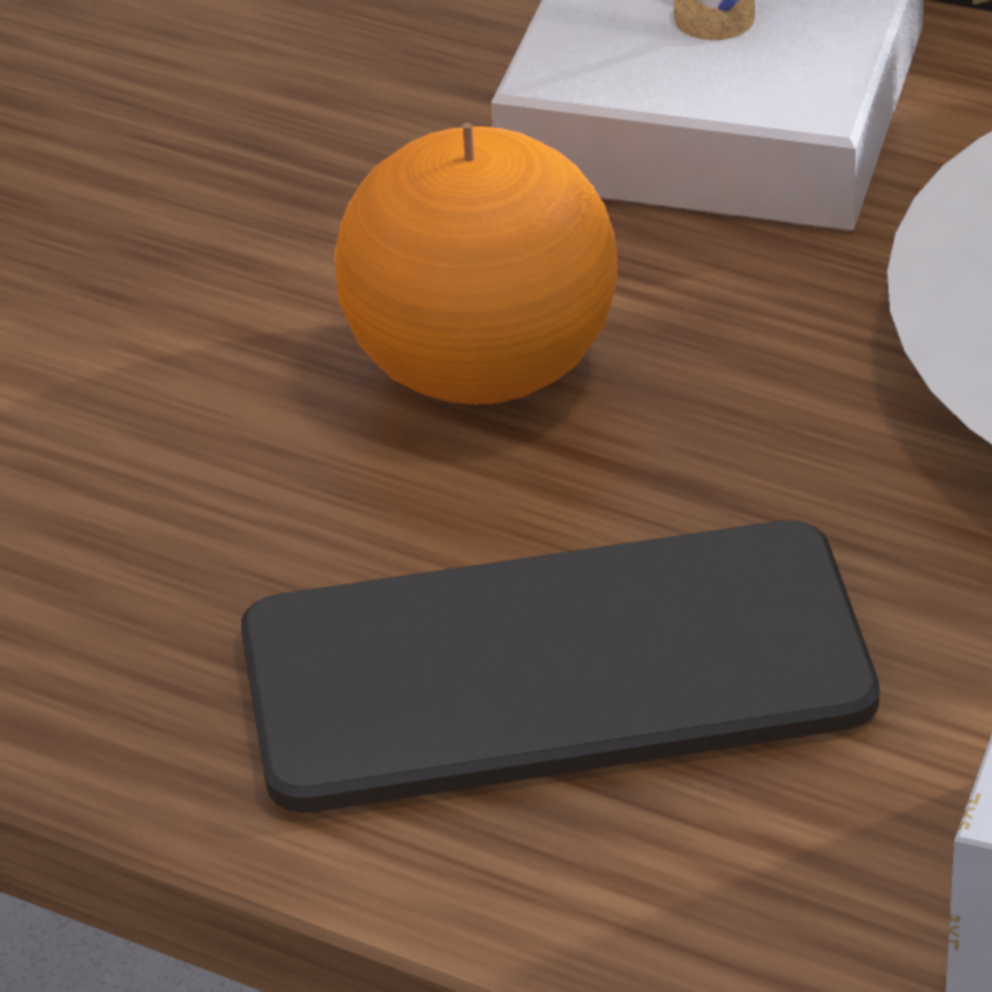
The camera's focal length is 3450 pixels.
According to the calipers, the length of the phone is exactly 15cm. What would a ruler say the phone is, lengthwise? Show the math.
Actual span = 15.0 cm (as stated)
So the length is 15.0 cm.
